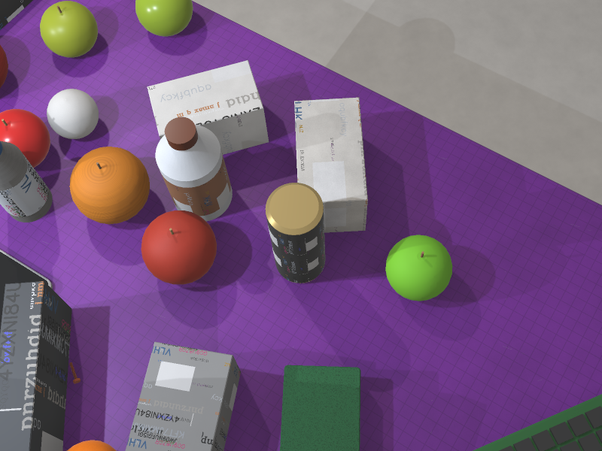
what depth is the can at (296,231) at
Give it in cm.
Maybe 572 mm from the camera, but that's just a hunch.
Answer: 69.1 centimetres.
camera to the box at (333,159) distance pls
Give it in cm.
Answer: 78.4 centimetres.
